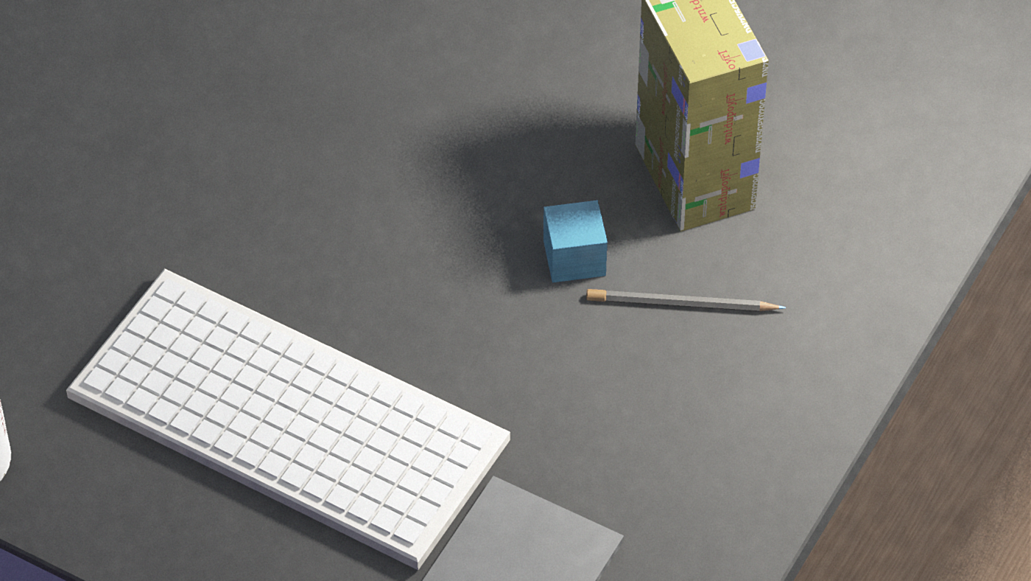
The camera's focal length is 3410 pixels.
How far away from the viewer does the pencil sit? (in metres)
2.56

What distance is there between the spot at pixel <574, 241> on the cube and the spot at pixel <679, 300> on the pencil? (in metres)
0.09

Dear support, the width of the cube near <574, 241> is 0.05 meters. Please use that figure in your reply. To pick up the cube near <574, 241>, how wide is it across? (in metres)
0.05

